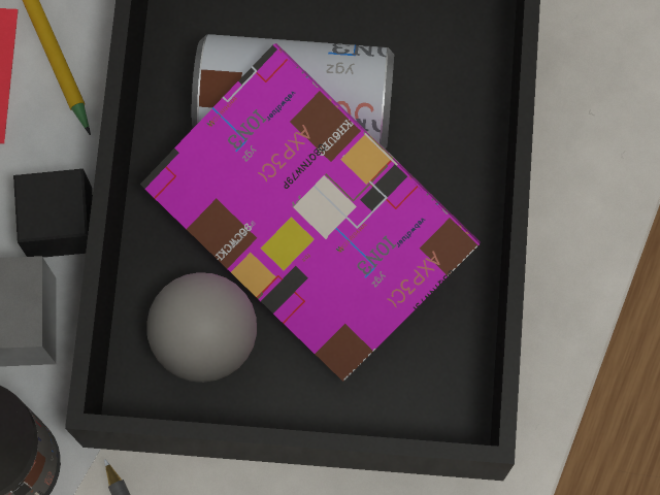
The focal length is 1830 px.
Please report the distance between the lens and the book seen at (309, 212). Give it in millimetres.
1114

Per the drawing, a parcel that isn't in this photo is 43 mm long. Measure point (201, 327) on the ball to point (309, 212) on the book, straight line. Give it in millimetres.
98

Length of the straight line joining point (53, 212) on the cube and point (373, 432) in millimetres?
239

